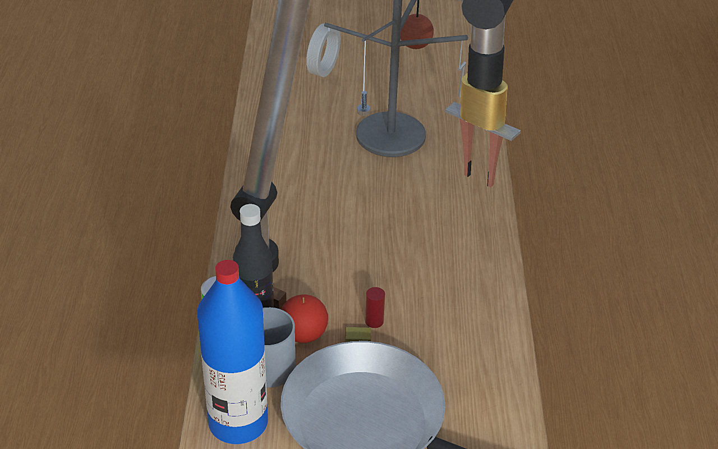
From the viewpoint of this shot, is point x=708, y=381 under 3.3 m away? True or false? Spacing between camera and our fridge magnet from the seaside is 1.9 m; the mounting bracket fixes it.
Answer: True.
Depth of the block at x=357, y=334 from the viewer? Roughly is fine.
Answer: 1.8 m.
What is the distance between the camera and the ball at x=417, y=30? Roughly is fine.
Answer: 2.1 m.
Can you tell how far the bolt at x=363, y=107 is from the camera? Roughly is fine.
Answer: 2 m.
